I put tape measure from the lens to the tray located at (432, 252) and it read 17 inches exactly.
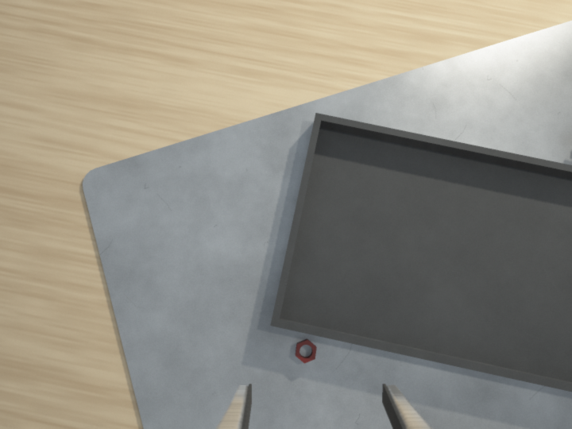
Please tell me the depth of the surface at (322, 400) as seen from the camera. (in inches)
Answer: 16 inches from the camera.
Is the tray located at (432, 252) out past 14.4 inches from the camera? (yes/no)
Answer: Yes
